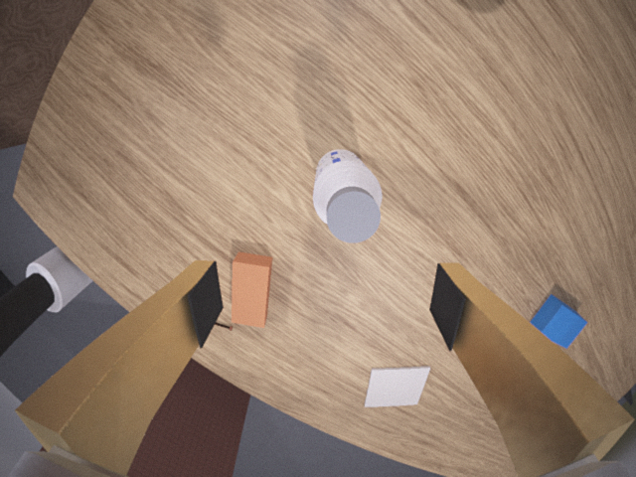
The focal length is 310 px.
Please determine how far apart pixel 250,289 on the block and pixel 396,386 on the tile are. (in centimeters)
about 26 cm
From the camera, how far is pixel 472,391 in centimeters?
about 43 cm
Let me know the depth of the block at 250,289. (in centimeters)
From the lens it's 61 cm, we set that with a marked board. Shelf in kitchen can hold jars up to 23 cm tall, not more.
61 cm
